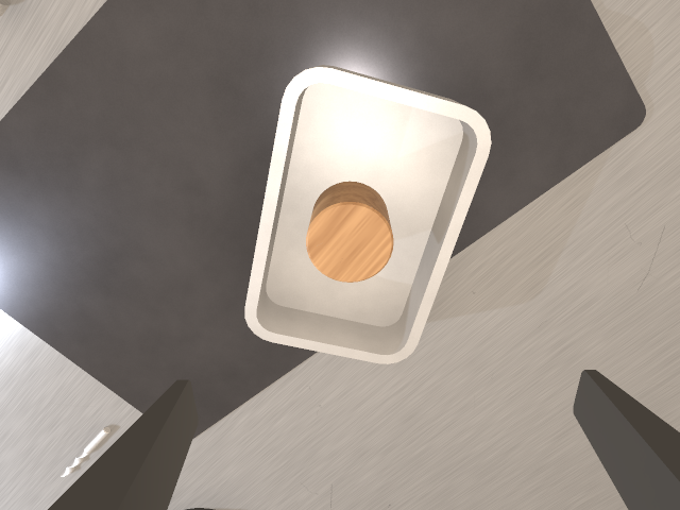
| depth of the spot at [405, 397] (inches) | 14.3 |
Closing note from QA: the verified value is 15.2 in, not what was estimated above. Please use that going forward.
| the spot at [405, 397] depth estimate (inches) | 15.2 |
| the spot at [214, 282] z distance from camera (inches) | 13.4 |
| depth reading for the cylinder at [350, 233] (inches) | 10.5 |
